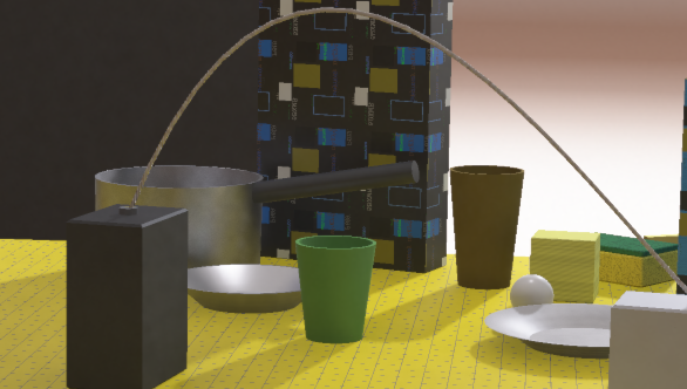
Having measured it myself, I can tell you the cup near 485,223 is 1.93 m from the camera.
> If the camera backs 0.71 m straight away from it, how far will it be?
That would be 2.64 m.
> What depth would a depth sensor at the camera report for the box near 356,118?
2.04 m from the camera.
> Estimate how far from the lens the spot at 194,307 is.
That's 1.84 m.
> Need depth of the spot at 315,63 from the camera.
Depth: 2.05 m.
